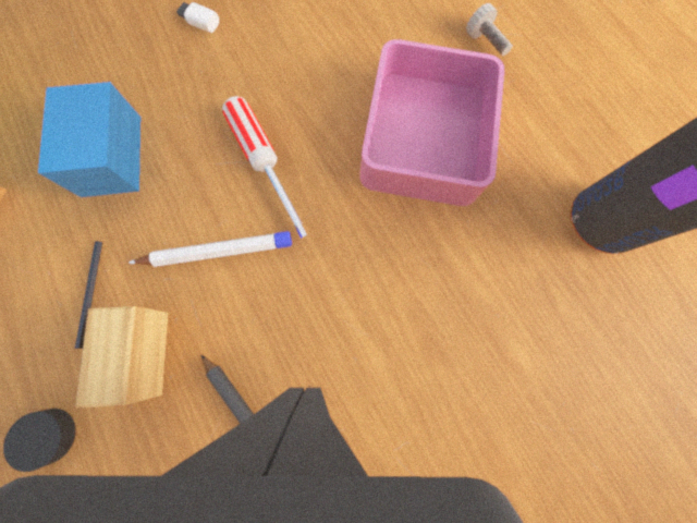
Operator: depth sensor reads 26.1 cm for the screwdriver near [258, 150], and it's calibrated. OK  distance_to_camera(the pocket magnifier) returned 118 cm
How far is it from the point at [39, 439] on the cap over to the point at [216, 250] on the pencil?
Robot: 16.1 cm
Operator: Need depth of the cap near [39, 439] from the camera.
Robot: 21.7 cm
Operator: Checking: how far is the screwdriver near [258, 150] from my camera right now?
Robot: 26.1 cm
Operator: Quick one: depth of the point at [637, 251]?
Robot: 26.9 cm
